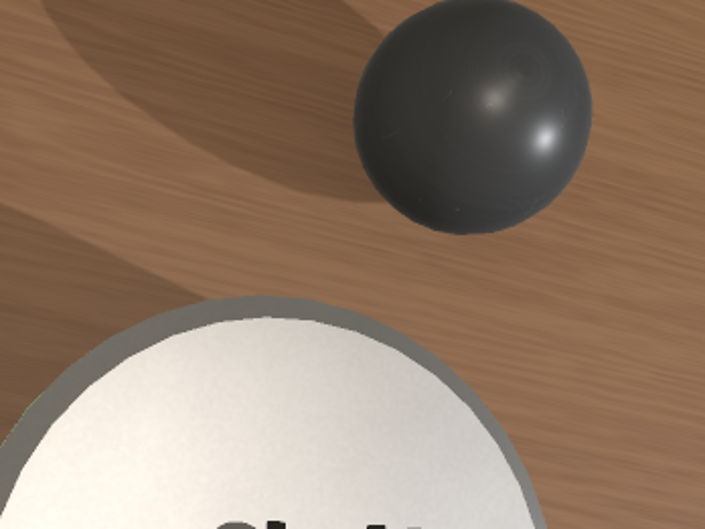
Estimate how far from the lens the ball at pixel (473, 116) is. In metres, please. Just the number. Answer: 0.155
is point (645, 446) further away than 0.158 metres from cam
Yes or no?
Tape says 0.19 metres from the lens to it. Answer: Yes.
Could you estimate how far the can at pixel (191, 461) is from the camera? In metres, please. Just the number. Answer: 0.129
